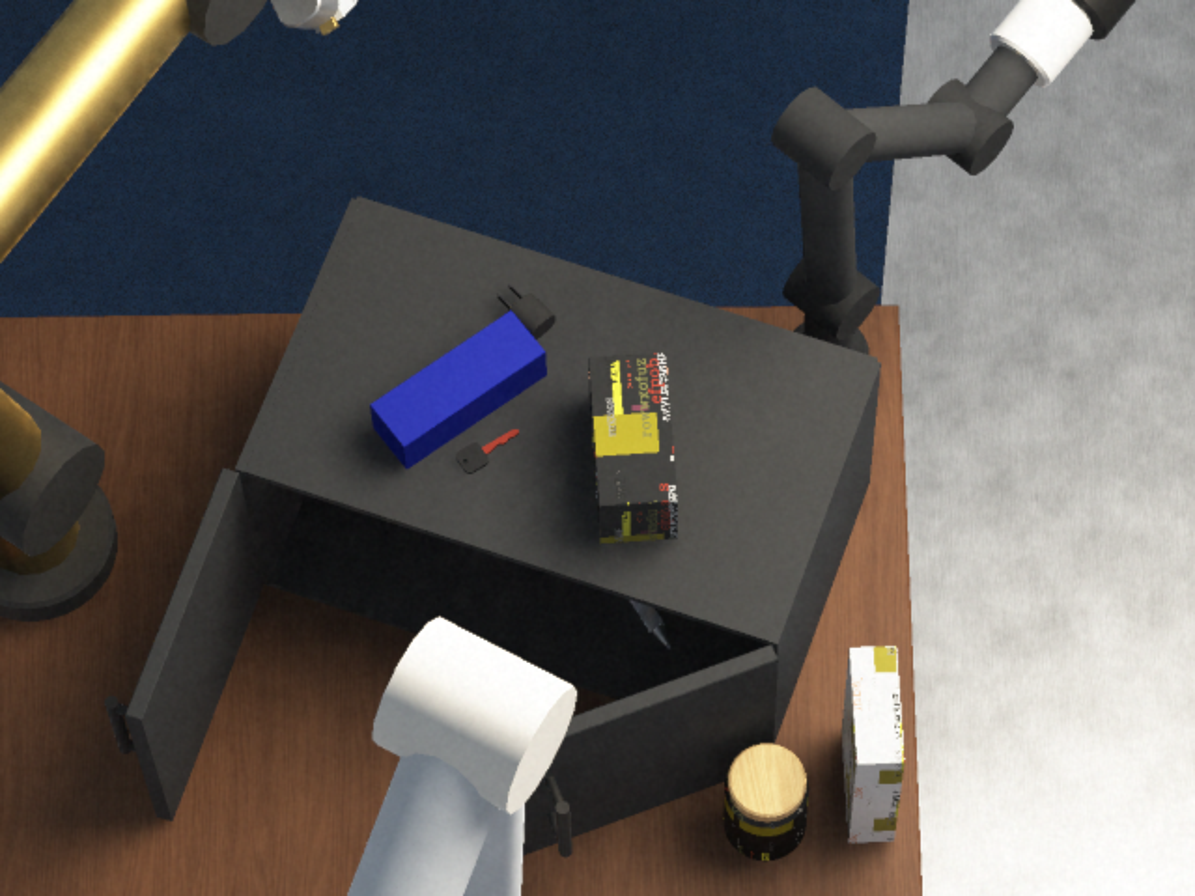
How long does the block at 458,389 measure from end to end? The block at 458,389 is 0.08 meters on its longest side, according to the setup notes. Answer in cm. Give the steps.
Physical span = 8.0 cm (your figure)
Answer: 8.0 cm
